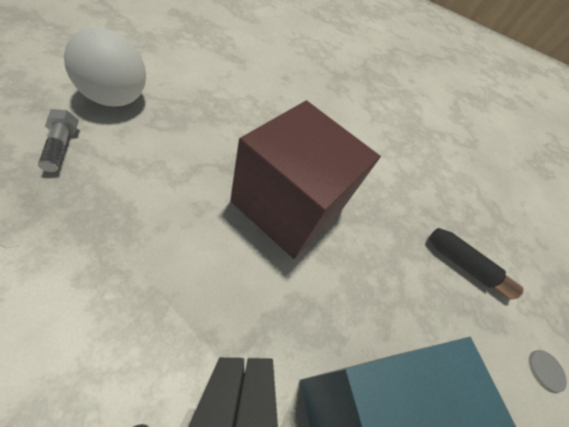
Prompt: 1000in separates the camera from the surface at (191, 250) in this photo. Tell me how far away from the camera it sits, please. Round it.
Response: It looks closer to 6in, so I'd double-check that 1000in.

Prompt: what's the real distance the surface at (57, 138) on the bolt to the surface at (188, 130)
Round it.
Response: 3in

